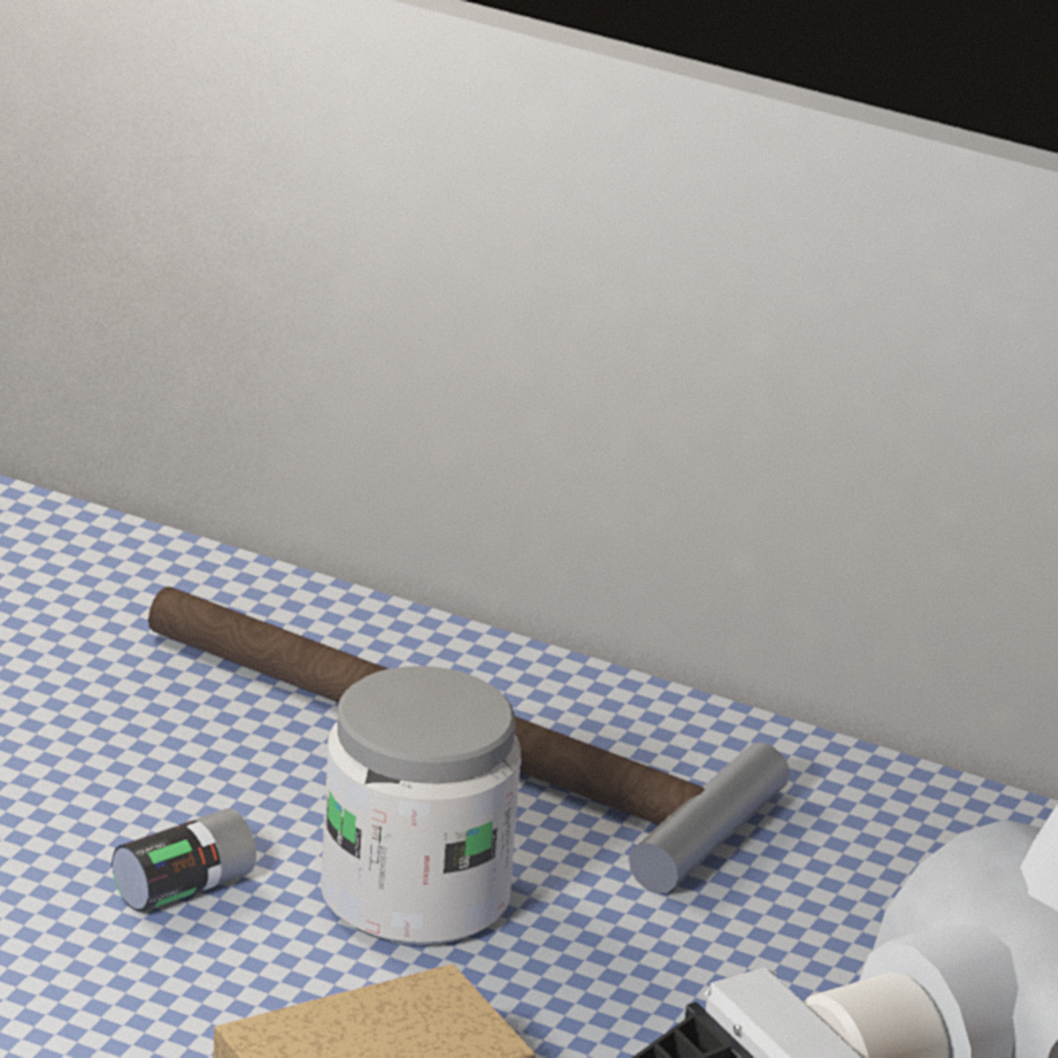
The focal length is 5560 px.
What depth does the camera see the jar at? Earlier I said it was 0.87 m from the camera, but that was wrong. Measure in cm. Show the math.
Real span ≈ 8.8 cm
Edges: (325, 800), (515, 810)
Span in pixels = √((515 - 325)² + (810 - 800)²) = 190 px
Depth = focal length × real span / span in pixels = 5560 × 8.8 / 190 = 257.5 cm
